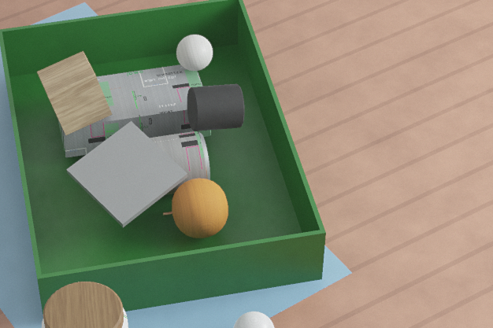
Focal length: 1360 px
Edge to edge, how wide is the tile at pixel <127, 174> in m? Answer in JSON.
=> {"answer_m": 0.09}
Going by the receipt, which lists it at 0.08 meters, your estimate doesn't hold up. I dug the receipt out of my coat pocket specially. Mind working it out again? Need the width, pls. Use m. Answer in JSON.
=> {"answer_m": 0.08}
